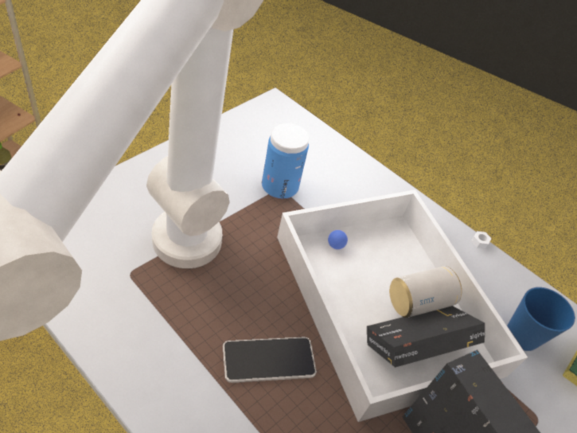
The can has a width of 7.2 cm.
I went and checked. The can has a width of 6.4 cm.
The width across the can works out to 6.4 cm.
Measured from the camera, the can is 85.9 cm away.
